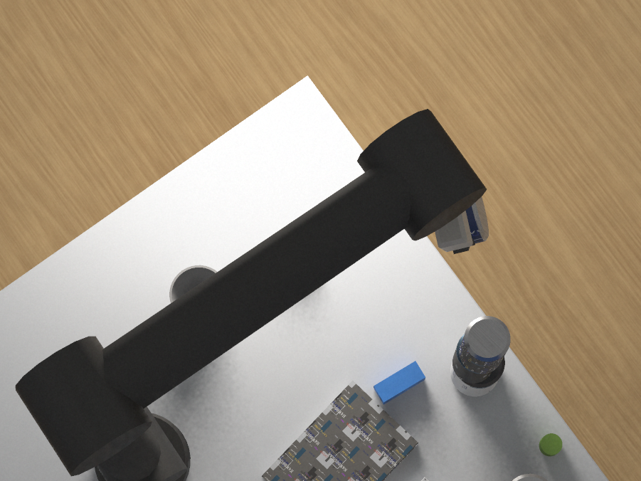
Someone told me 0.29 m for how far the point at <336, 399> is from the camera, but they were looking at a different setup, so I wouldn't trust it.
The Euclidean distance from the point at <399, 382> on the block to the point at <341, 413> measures 0.09 m.
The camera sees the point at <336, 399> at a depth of 2.44 m.
